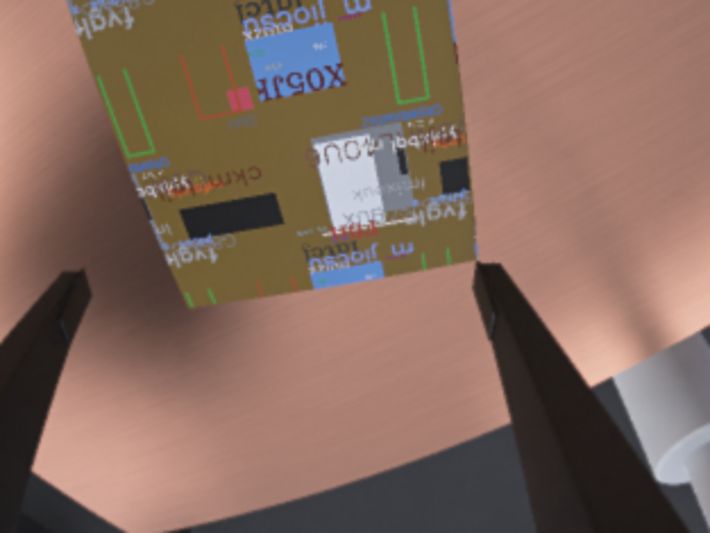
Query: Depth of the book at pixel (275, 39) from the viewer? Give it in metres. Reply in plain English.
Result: Maybe 0.199 metres.
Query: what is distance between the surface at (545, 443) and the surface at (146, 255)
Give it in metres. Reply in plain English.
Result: It's about 0.253 metres.
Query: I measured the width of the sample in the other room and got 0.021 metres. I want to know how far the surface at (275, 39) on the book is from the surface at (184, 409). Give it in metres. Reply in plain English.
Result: Around 0.255 metres, point to point.
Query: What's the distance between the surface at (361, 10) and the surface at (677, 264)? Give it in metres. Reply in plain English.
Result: It comes to 0.239 metres.
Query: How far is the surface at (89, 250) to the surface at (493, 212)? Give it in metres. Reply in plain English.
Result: ~0.2 metres
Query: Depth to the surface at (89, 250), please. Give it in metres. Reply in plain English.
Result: 0.292 metres from the camera.
